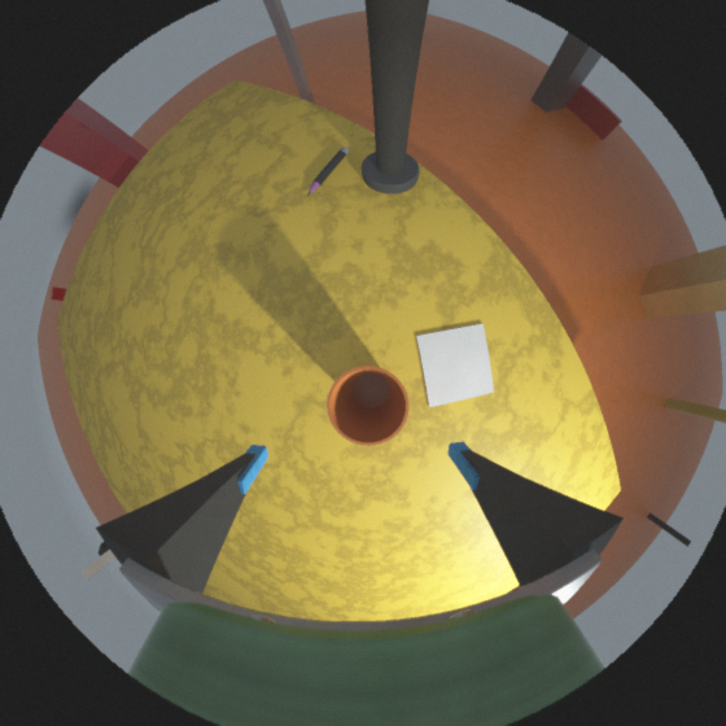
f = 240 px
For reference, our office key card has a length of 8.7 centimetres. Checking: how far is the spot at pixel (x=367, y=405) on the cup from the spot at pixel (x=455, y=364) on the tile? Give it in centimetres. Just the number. 13
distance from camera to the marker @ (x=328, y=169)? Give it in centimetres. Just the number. 29.6
